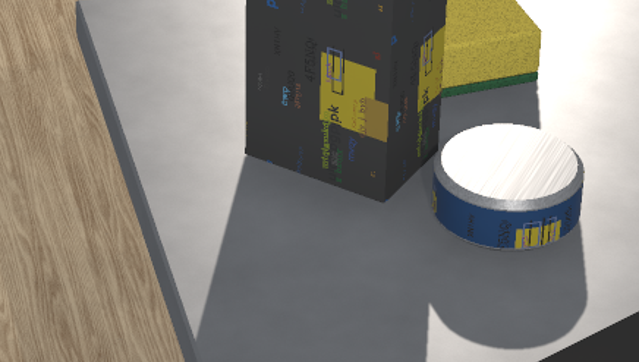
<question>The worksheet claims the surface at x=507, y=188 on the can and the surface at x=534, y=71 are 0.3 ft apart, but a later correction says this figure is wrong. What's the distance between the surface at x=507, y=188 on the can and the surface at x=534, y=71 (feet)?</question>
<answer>Roughly 0.6 ft.</answer>
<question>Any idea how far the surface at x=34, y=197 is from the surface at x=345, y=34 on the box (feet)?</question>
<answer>Roughly 4.9 ft.</answer>
